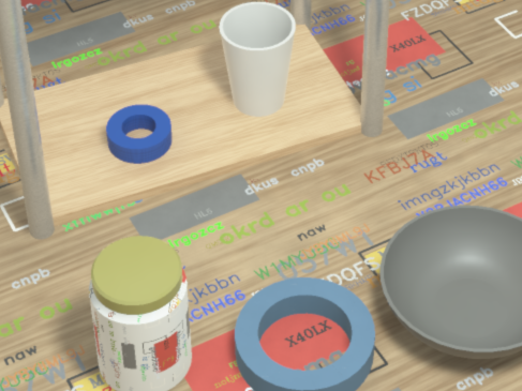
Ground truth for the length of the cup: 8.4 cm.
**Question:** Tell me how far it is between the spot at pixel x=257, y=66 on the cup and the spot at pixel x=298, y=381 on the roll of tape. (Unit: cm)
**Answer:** roughly 24.4 cm

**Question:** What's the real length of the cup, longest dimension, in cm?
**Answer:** 8.4 cm

